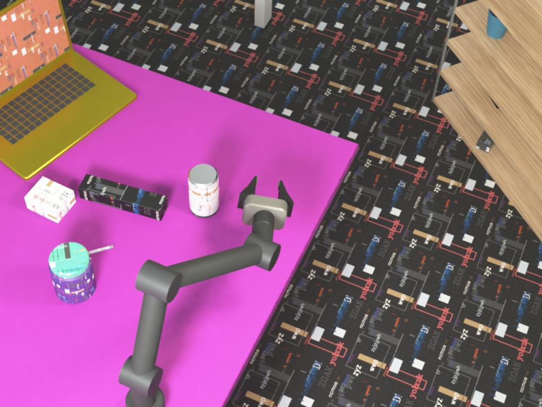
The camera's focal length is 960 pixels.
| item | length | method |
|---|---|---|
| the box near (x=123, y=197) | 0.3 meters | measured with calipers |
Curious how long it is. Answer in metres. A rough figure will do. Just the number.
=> 0.3
